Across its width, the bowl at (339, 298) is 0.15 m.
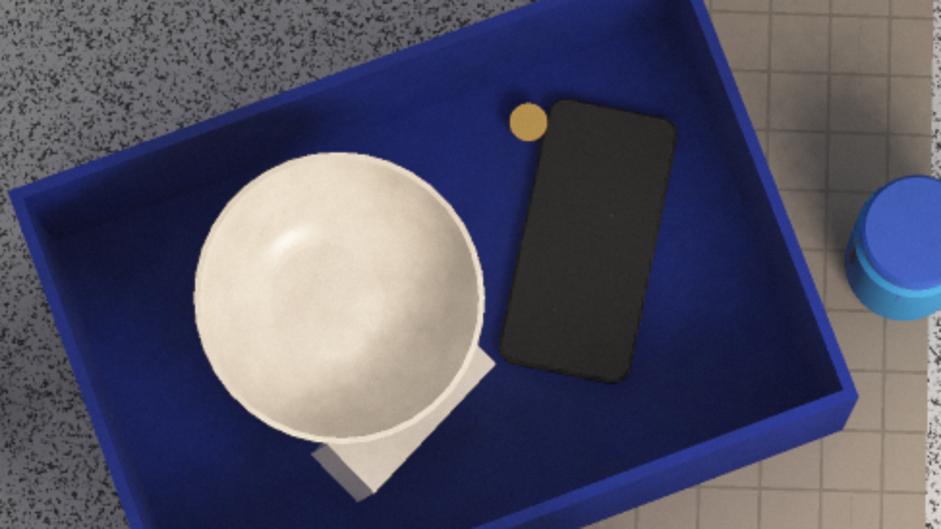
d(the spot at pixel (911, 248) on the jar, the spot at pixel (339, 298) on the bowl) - 0.3 m
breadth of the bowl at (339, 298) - 0.15 m
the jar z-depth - 1.94 m
